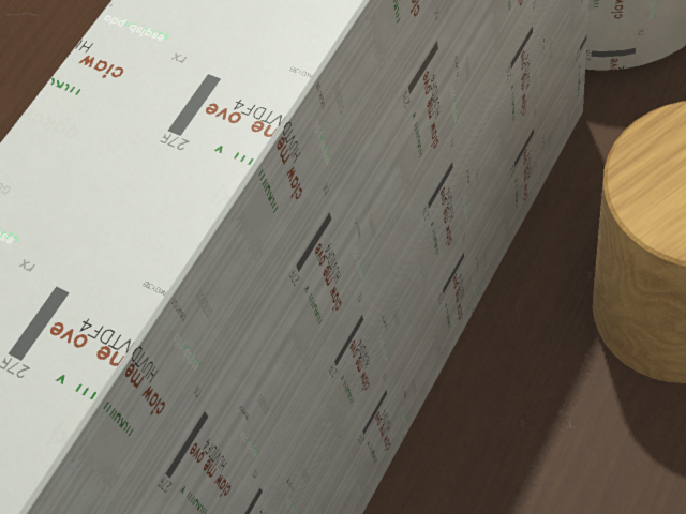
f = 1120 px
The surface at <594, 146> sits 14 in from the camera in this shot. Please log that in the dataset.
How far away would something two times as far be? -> 28 in
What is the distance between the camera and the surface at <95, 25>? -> ~7.7 in
